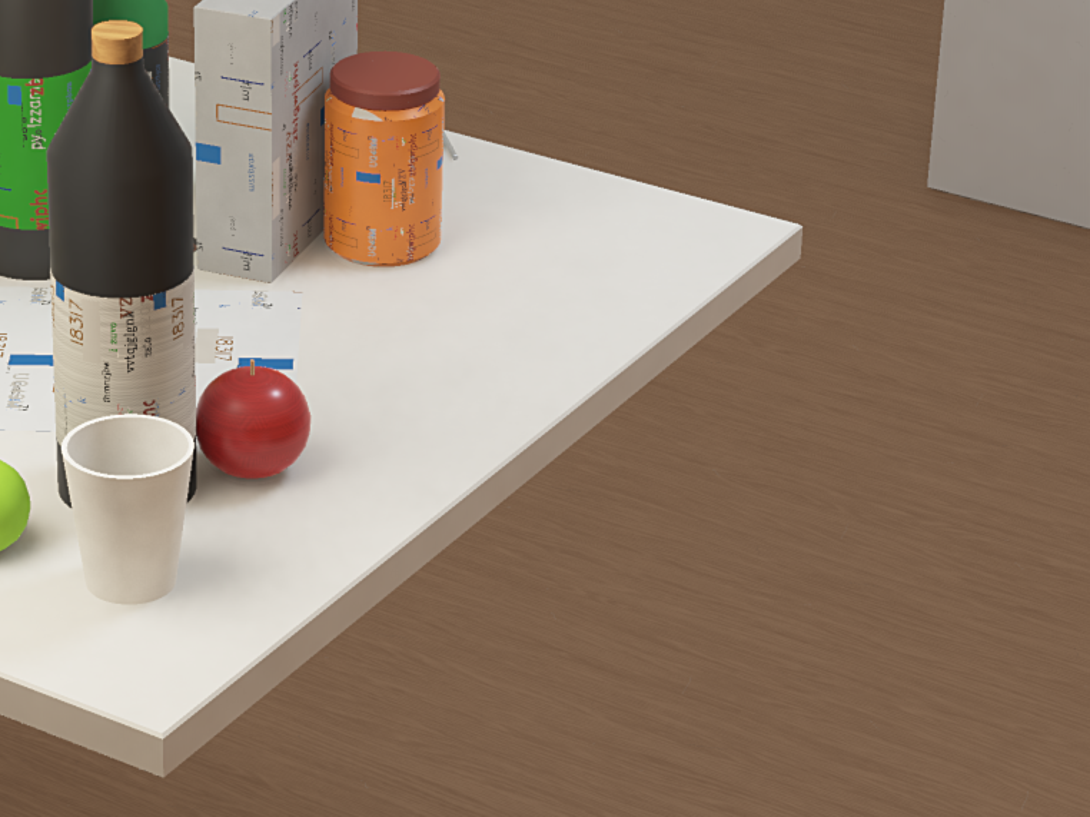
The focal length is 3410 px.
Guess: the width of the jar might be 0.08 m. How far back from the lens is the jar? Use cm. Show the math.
Real size ~ 8.3 cm
Endpoints: (324, 158), (442, 160)
Size in the image = sqrt((442 - 324)**2 + (160 - 158)**2) = 118 px
Depth = focal length * real size / size in the image = 3410 * 8.3 / 118 = 239.9 cm
